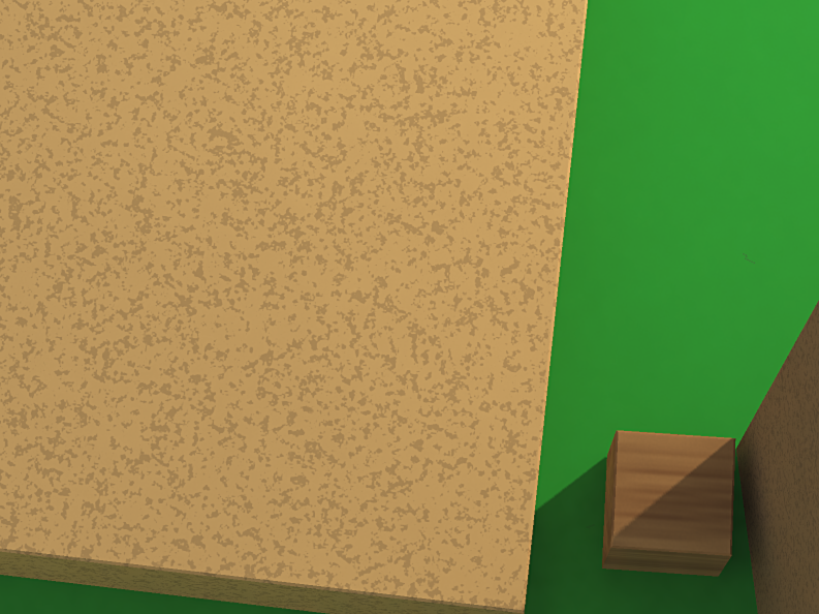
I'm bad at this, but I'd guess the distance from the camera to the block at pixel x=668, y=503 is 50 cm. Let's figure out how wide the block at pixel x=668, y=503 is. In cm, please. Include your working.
Depth ≈ 85.8 cm
Endpoints: (605, 499), (733, 507)
Size in pixels = √((733 − 605)² + (507 − 499)²) = 128 px
Focal length ≈ 2900 px
Actual size = depth × size in pixels / focal length = 85.8 × 128 / 2900 = 3.8 cm
